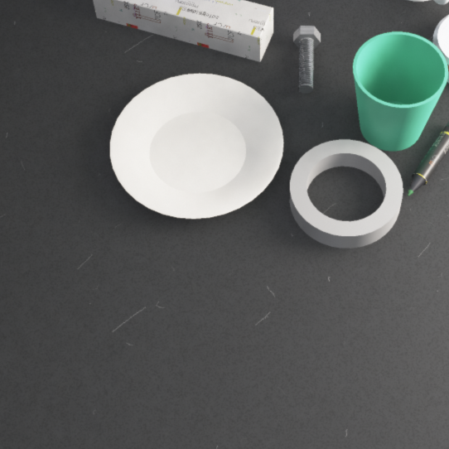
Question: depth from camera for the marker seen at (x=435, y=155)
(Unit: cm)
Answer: 100.9cm

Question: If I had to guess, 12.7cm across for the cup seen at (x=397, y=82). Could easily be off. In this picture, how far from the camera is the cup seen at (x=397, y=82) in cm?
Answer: 103.7cm

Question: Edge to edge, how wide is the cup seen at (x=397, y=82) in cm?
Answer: 8.8cm

